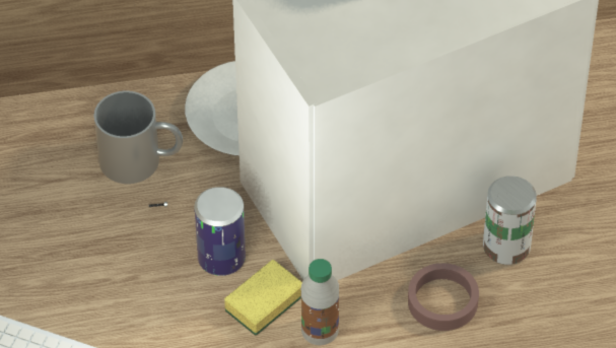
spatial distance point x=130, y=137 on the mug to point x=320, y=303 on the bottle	0.4 m
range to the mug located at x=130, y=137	3.3 m
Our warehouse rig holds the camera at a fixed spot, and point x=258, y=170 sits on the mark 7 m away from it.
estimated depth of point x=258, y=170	7 m
